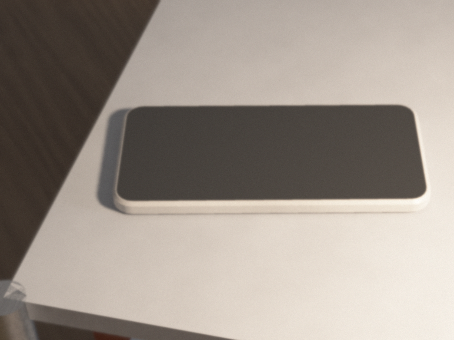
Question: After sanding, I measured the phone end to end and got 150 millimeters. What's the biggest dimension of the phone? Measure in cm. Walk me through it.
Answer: Real span ≈ 15.0 cm (your figure)
No estimate is needed, so the answer is 15.0 cm.
